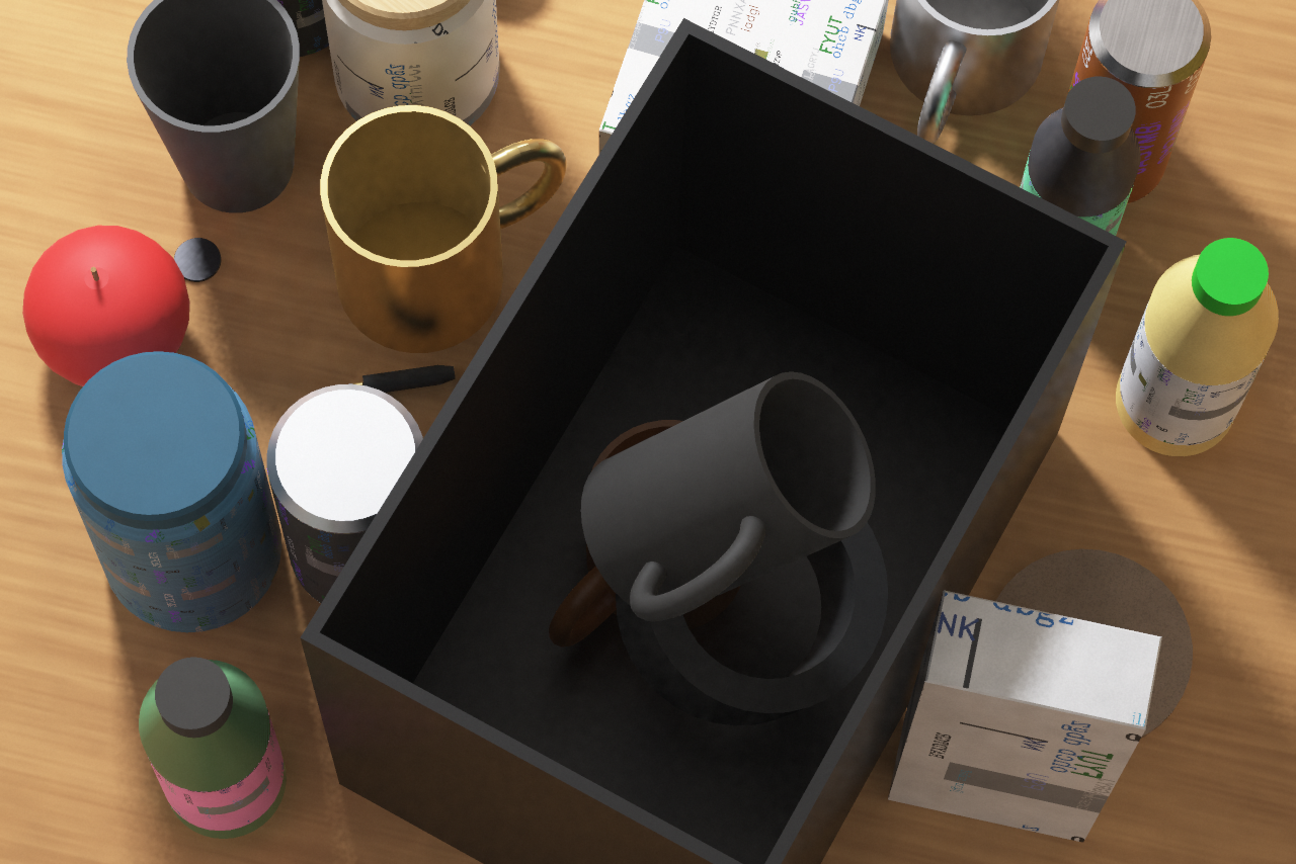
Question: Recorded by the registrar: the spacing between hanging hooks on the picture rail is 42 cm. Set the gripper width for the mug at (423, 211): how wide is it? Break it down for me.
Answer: Distance ≈ 155.3 cm
Edges: (323, 167), (502, 262)
Span in pixels = sqrt((502 - 323)^2 + (262 - 167)^2) = 203 px
Focal length ≈ 3530 px
True span = distance * span in pixels / focal length = 155.3 * 203 / 3530 = 8.9 cm
